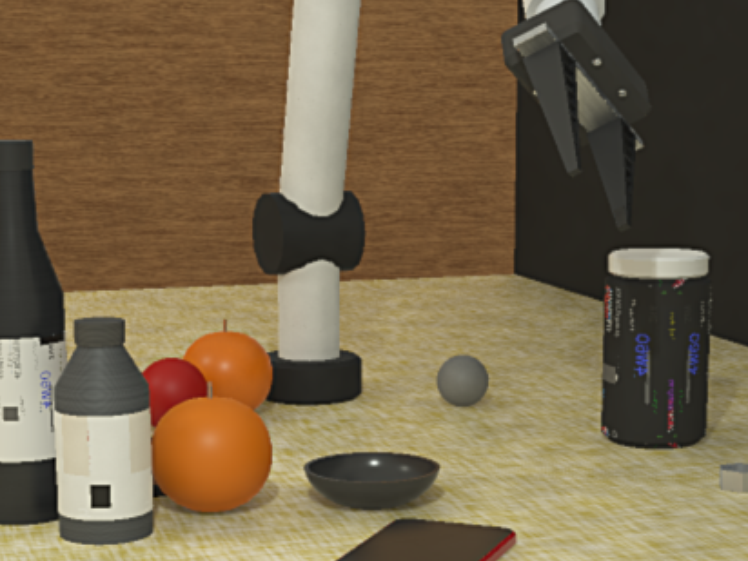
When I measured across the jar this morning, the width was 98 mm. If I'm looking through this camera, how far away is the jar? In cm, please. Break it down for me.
Physical span ≈ 9.8 cm (your figure)
Opposite edges: (602, 347), (708, 350)
Span in pixels = √((708 − 602)² + (350 − 347)²) = 106 px
Focal length ≈ 1720 px
Depth = focal length × physical span / span in pixels = 1720 × 9.8 / 106 = 159.0 cm
